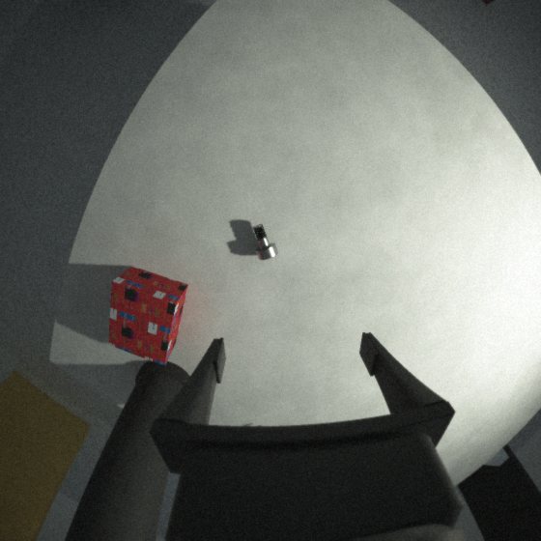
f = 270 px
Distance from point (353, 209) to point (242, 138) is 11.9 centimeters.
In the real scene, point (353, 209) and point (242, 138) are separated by 11.9 centimeters, point to point.
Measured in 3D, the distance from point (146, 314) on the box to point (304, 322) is 15.7 centimeters.
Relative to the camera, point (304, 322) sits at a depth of 27.9 centimeters.
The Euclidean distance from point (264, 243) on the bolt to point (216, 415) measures 24.3 centimeters.
